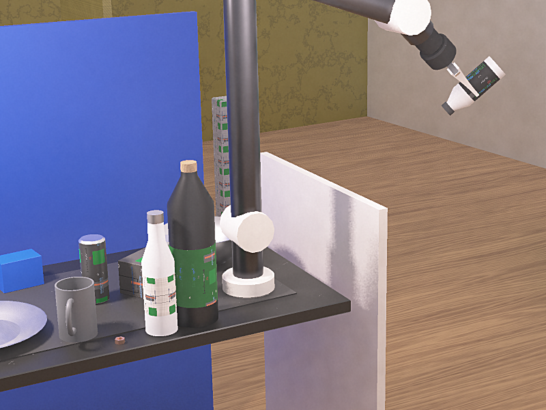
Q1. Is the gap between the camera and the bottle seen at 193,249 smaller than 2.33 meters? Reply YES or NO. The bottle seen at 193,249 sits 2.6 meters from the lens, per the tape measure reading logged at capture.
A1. NO

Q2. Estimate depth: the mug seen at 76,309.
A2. 2.56 meters

